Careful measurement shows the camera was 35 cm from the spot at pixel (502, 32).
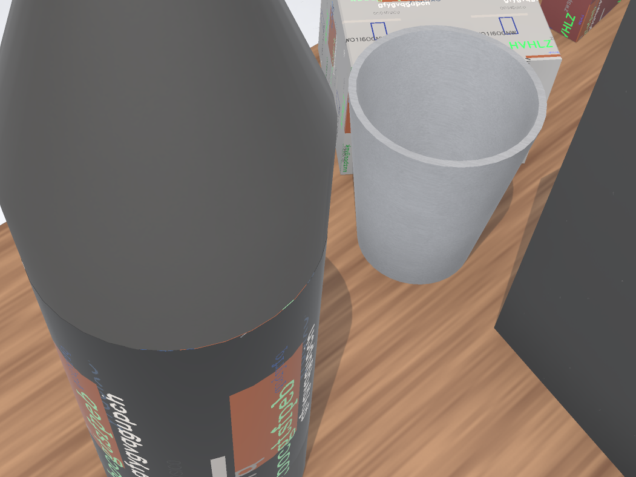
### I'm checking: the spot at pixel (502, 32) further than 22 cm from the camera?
yes

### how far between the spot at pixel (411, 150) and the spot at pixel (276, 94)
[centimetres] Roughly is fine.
22 cm

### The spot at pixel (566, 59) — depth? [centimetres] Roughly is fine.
44 cm

